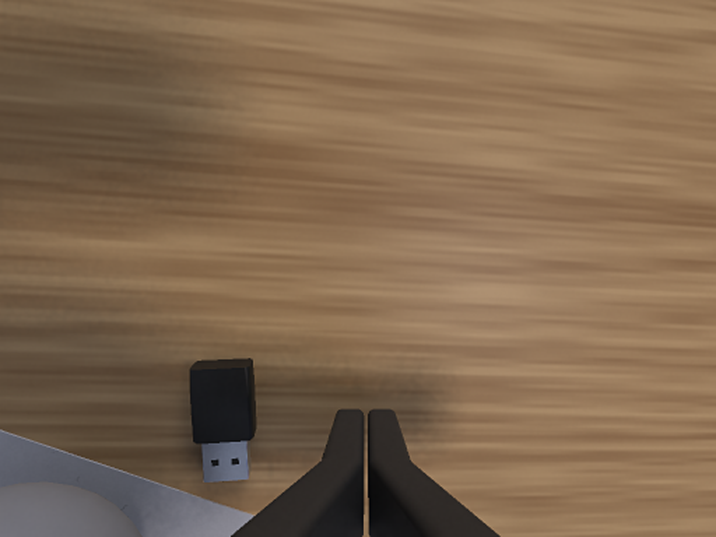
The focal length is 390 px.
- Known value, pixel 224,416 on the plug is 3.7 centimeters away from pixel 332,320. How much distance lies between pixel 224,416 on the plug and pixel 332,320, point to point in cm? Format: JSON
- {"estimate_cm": 3.7}
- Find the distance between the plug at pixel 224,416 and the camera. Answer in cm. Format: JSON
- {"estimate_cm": 10.2}
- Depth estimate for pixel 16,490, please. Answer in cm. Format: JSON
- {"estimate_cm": 8.4}
